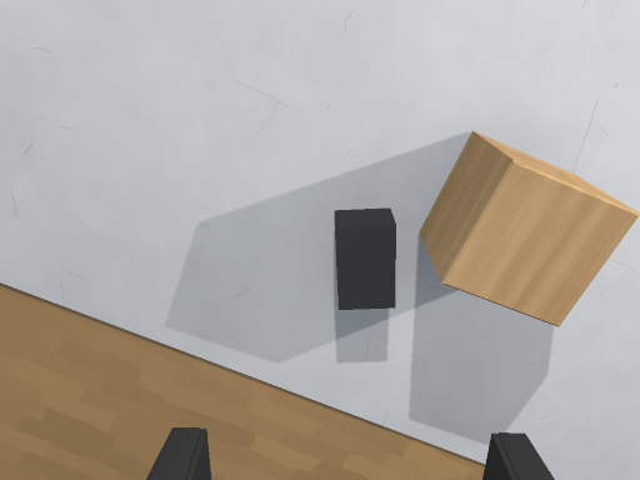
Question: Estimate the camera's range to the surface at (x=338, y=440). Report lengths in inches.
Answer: Around 13 inches.

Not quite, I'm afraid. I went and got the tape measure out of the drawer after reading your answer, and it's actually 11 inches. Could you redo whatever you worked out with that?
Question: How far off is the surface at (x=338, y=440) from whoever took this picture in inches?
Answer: It's 11 inches, as stated.

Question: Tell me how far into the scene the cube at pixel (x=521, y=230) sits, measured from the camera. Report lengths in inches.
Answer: 7 inches.

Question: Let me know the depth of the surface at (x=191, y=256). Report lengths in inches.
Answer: Depth: 9 inches.

